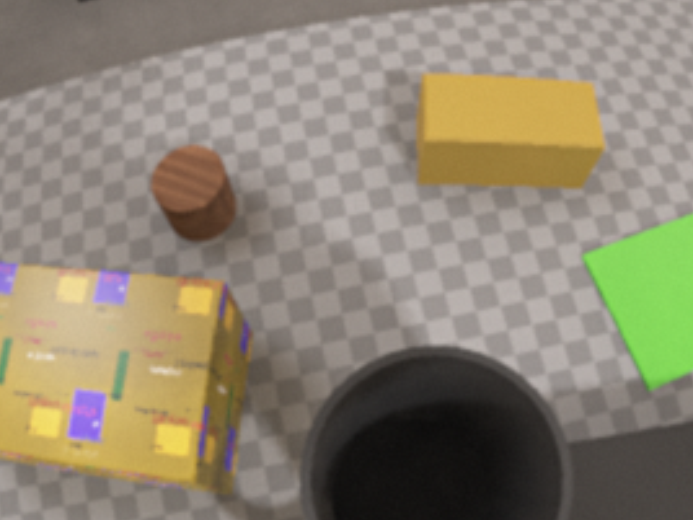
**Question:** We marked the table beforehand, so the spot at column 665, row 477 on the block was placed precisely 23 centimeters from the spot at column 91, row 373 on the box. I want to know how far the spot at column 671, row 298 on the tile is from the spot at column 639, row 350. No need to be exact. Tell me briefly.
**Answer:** It comes to 3 centimeters.

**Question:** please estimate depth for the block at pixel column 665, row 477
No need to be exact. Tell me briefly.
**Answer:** That's 24 centimeters.

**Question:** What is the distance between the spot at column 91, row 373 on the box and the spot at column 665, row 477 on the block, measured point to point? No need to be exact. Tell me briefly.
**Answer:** 23 centimeters, as you mentioned.

